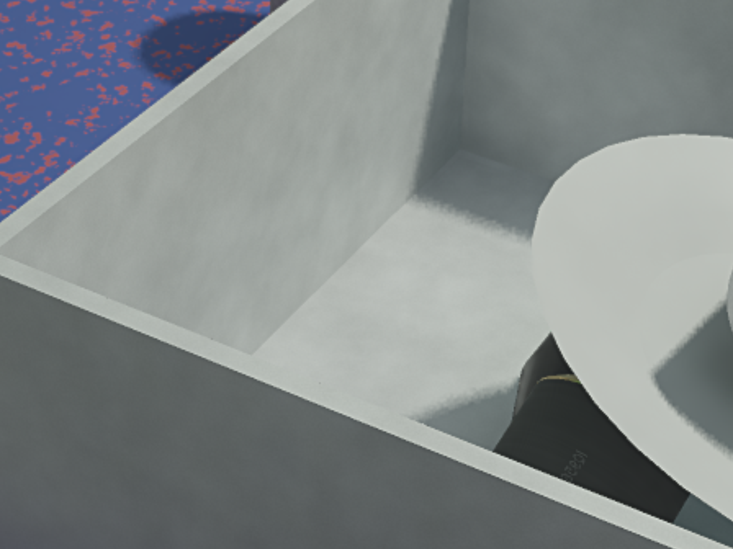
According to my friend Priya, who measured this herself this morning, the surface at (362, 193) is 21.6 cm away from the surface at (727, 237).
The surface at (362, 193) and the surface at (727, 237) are 21.6 cm apart.
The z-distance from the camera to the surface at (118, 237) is 76.9 cm.
